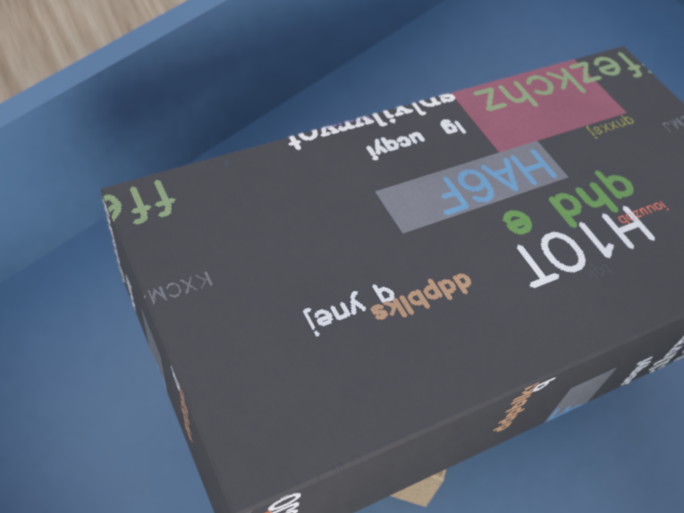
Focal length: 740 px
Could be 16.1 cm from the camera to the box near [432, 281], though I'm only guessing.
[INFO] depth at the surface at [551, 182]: 20.7 cm.
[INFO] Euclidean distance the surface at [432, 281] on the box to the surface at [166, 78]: 14.4 cm.
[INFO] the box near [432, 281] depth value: 18.2 cm.
